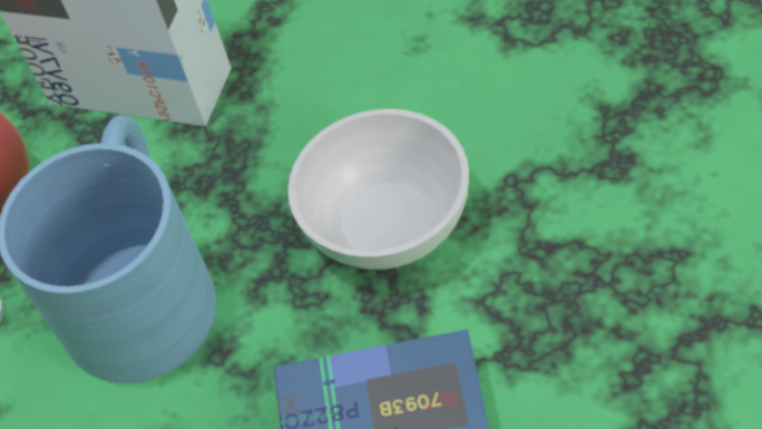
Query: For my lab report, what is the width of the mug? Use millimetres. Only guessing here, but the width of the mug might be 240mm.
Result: Approximately 74mm.
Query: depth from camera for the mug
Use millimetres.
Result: Approximately 640mm.
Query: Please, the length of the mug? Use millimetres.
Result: Approximately 111mm.
